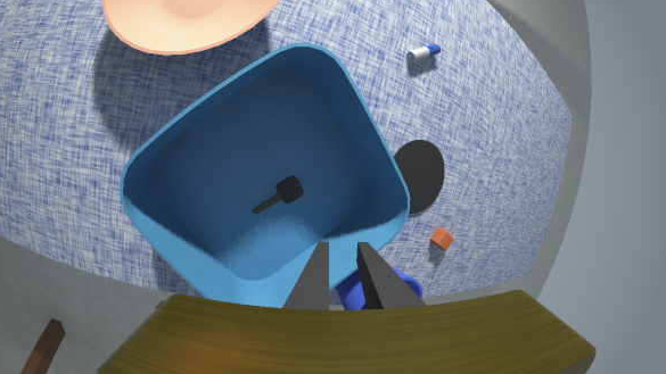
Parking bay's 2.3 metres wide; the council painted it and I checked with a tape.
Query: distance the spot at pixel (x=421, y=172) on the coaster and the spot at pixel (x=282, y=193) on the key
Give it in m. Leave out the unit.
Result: 0.179
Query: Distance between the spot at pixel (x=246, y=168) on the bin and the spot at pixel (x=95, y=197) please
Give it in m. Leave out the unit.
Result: 0.173
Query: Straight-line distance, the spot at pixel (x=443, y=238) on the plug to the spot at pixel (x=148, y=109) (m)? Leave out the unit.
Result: 0.399
